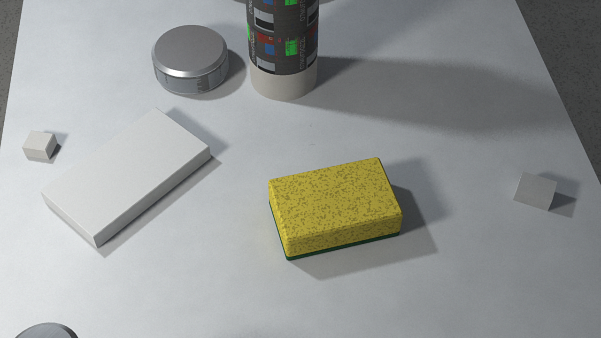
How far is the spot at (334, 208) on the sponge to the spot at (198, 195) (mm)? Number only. 146
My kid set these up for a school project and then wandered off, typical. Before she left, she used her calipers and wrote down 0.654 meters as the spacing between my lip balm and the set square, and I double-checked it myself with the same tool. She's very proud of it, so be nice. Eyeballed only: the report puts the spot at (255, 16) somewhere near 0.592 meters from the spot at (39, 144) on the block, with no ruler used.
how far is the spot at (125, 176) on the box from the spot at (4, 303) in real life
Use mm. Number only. 164
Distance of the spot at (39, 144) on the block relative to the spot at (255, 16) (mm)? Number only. 260
